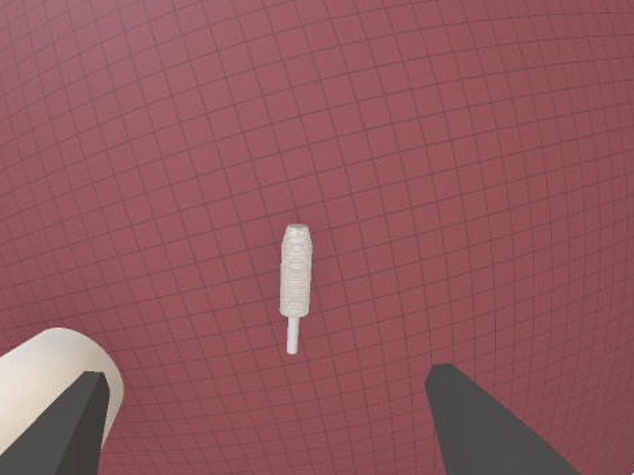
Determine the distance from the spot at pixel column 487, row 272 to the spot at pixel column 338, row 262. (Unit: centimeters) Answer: 6.2
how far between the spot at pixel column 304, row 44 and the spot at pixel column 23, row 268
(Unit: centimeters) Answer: 15
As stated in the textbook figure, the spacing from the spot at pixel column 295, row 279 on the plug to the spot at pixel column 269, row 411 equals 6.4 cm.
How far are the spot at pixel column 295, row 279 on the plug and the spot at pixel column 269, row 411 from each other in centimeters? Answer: 6.4
